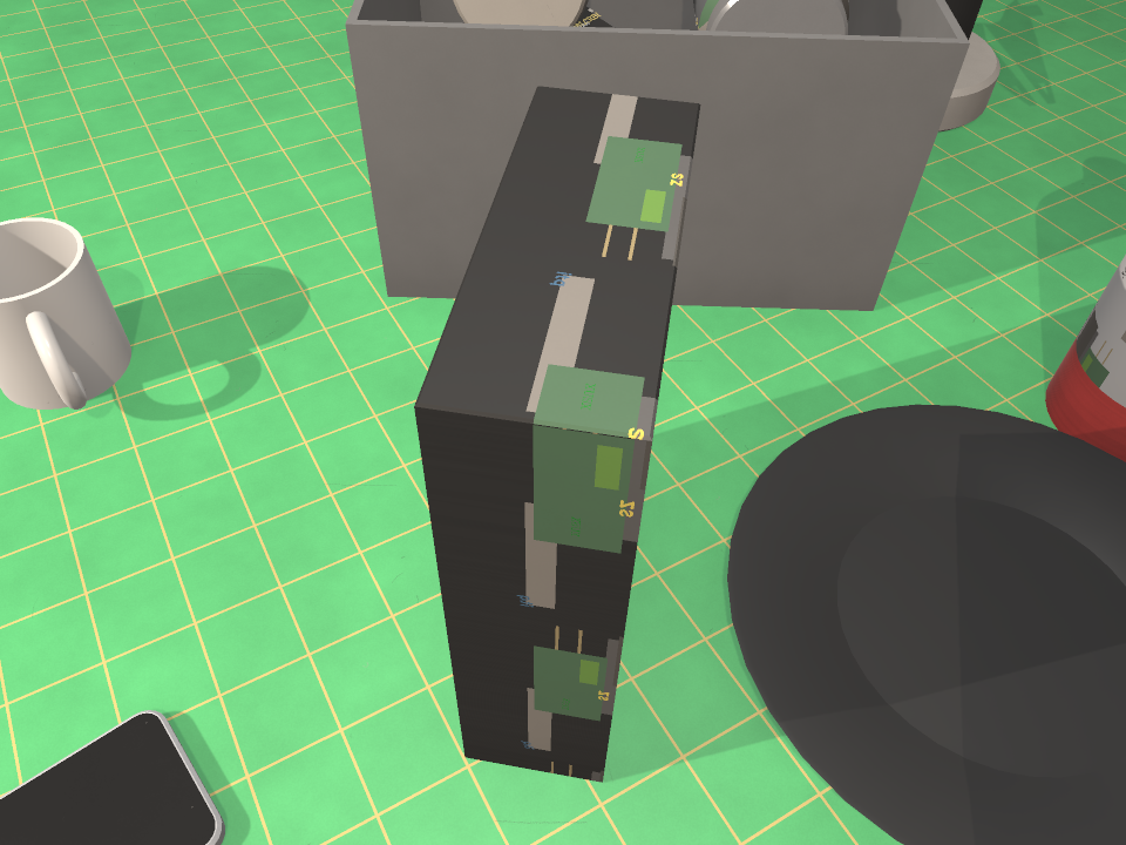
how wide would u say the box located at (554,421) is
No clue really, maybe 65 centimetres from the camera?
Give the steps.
Depth ≈ 21.7 cm
Opposite edges: (414, 409), (652, 443)
Apparent size = √((652 - 414)² + (443 - 409)²) = 240 px
Focal length ≈ 920 px
True size = depth × apparent size / focal length = 21.7 × 240 / 920 = 5.7 cm
